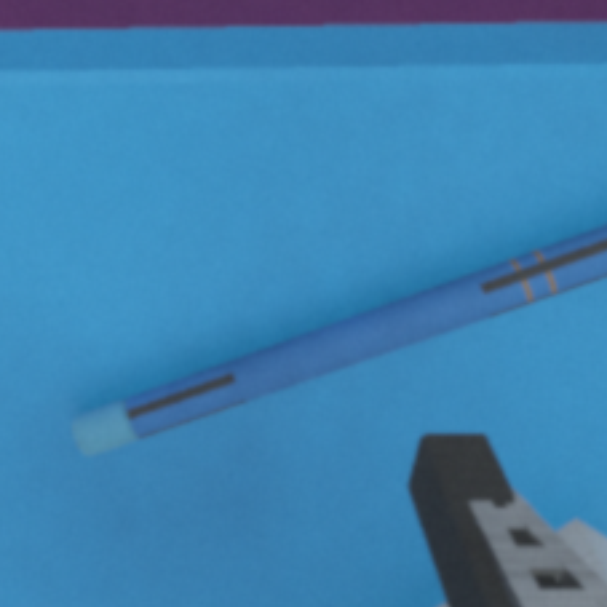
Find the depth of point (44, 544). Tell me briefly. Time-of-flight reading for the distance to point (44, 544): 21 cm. 21 cm.
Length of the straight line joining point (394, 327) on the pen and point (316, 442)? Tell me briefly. 4.3 cm
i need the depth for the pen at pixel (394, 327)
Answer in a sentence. It's 17.3 cm away.
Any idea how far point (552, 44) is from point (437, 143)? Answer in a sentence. I get 3 cm.
